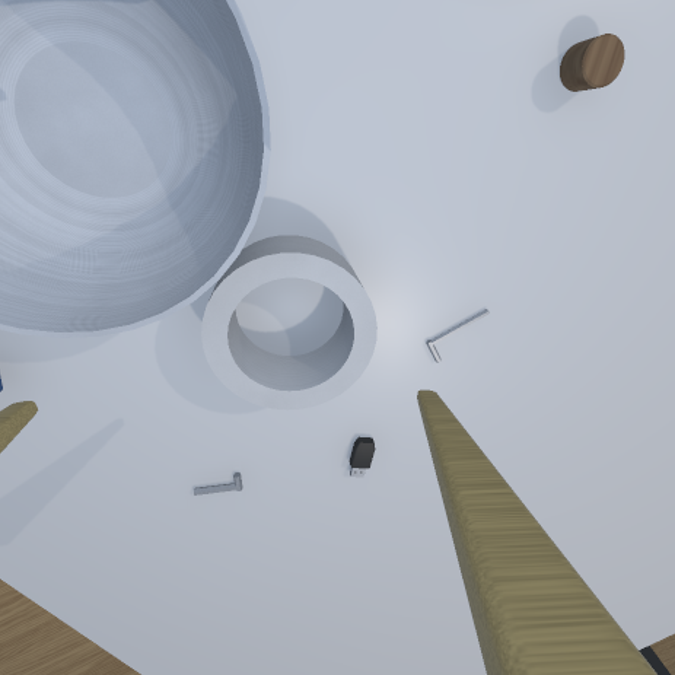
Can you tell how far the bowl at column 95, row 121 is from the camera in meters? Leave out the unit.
0.229
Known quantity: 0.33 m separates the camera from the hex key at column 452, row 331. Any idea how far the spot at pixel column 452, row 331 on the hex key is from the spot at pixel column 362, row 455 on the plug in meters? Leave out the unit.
0.135
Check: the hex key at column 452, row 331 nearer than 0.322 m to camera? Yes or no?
no
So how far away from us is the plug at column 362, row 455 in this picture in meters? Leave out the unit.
0.366
